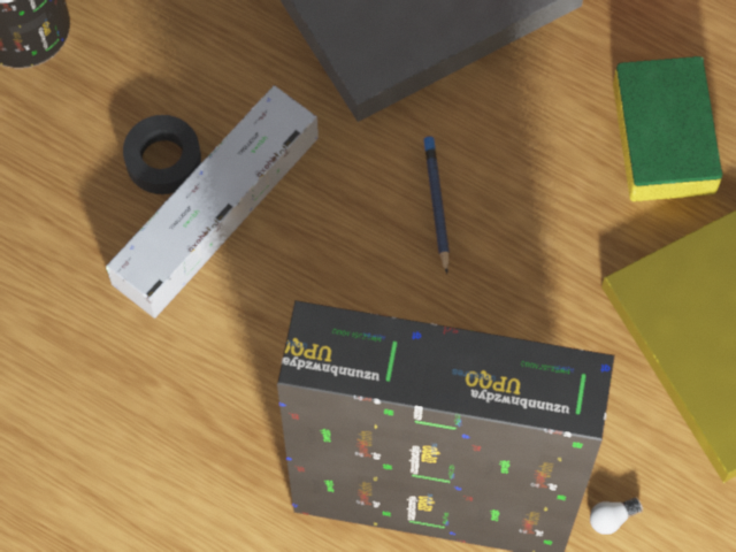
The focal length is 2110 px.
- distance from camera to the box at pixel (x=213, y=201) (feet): 5
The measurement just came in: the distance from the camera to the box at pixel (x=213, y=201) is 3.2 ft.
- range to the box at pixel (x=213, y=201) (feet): 3.2
